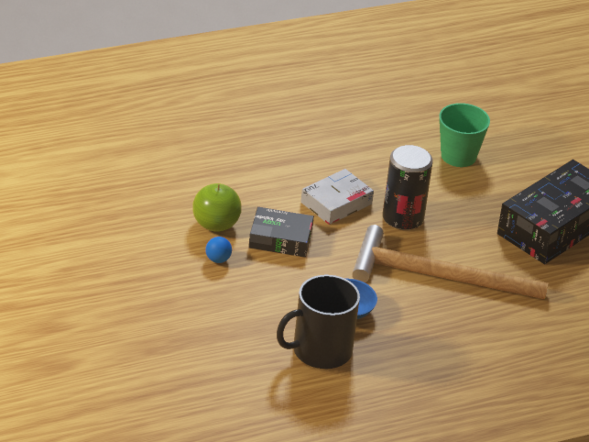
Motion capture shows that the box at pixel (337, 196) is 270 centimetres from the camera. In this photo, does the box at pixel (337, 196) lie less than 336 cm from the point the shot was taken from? Yep.
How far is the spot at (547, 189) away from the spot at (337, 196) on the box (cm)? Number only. 25
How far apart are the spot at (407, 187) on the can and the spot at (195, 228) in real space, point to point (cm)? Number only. 25
